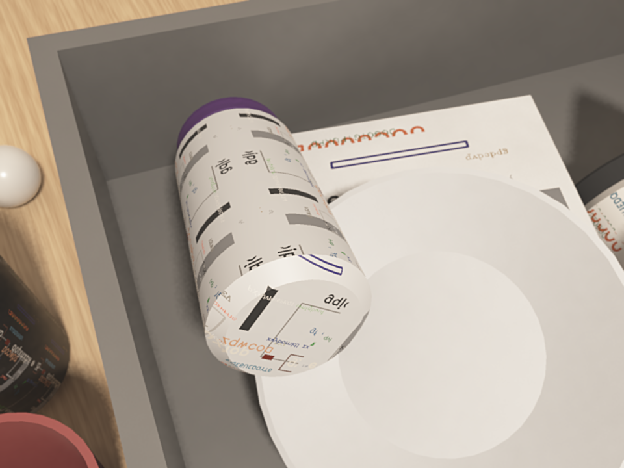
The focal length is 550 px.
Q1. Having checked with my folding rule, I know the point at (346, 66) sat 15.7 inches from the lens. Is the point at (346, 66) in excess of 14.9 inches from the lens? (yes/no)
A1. yes

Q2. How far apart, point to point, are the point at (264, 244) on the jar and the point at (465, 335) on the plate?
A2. ~5.2 inches

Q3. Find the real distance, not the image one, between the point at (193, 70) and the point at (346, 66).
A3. ~4.5 inches

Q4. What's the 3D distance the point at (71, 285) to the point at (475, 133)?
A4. ~11.5 inches

